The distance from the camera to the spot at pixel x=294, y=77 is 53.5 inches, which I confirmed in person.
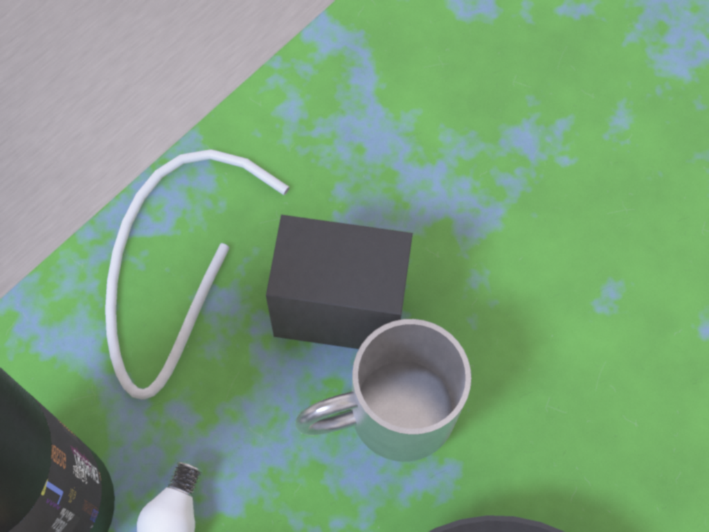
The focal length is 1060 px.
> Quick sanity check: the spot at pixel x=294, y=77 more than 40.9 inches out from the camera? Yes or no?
yes
